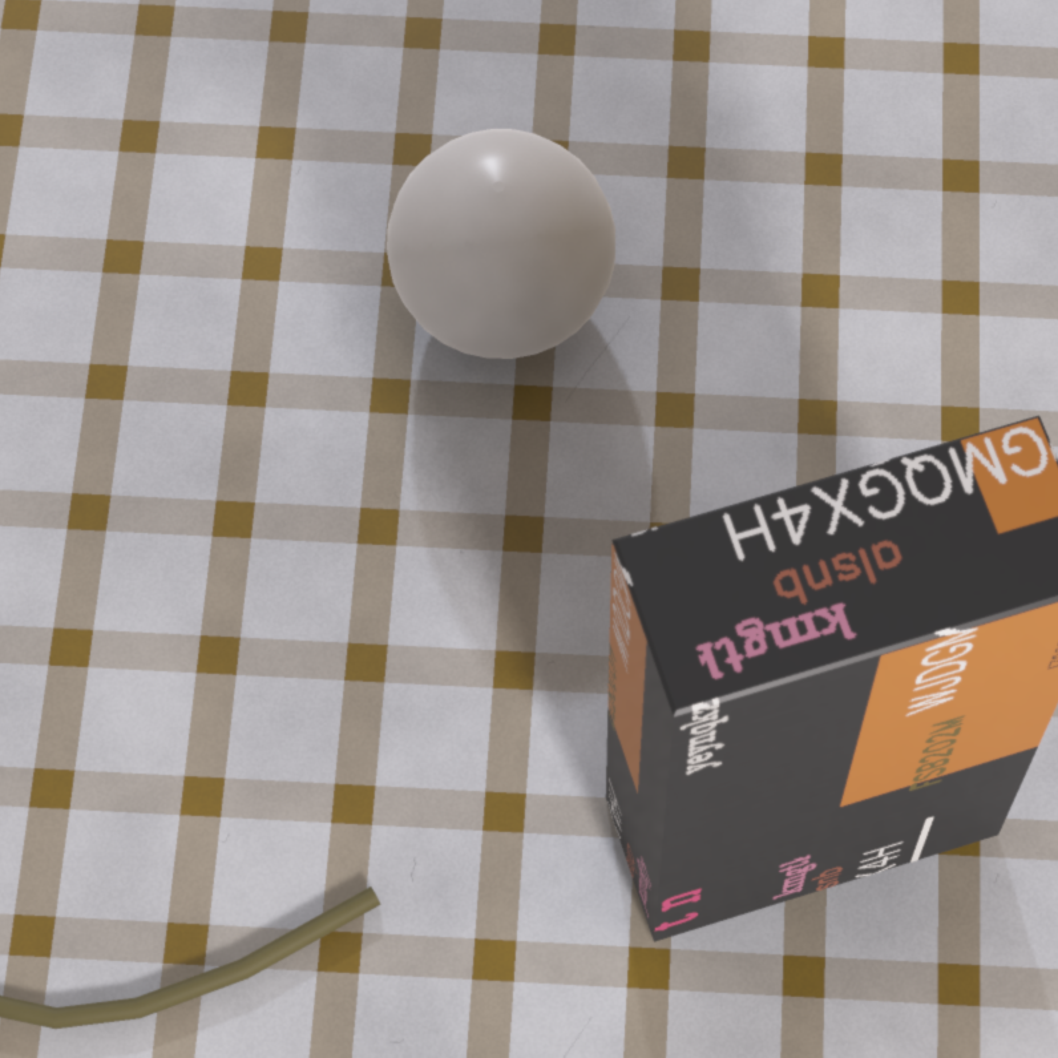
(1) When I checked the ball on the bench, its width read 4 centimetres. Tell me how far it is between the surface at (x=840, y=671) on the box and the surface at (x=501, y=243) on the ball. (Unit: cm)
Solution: 13.8 centimeters
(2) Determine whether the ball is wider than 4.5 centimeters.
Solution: no
